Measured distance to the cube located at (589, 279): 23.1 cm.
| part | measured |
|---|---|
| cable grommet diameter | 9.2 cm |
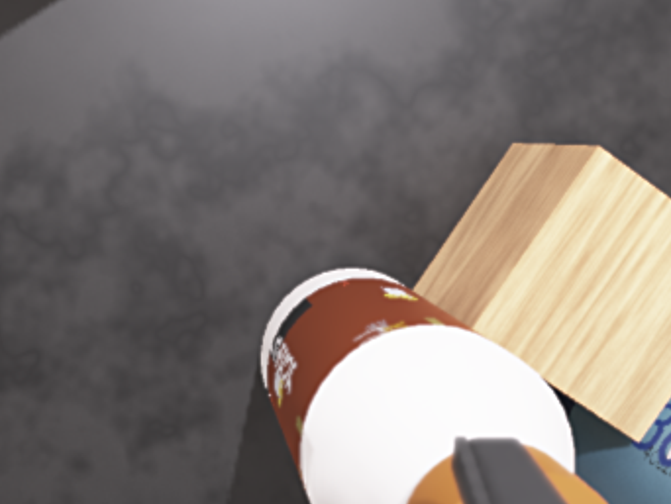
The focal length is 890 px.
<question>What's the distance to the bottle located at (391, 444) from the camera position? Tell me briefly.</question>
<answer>In camera coordinates, the bottle located at (391, 444) has a depth of 16.5 cm.</answer>
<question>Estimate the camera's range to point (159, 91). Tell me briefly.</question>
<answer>The depth of point (159, 91) is 25.8 cm.</answer>
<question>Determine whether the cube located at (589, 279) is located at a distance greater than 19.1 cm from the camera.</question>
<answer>yep</answer>
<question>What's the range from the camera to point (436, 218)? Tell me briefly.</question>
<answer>Seen from the camera, point (436, 218) lies at a depth of 27.9 cm.</answer>
